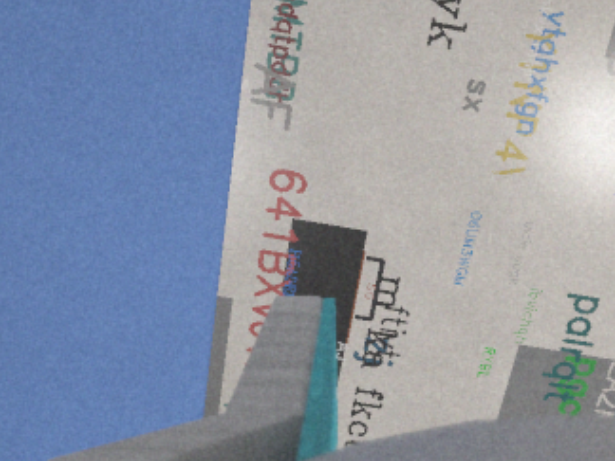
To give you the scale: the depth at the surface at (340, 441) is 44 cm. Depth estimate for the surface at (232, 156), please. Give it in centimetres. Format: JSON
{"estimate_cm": 37.7}
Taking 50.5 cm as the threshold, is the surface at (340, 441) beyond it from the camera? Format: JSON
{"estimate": false}
